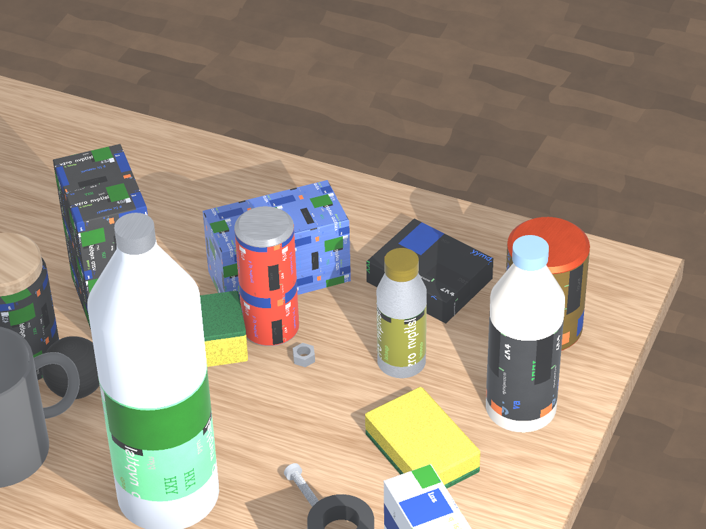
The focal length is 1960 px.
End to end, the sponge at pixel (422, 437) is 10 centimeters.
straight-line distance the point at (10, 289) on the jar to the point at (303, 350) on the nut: 29 centimeters
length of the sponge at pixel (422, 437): 10 centimeters
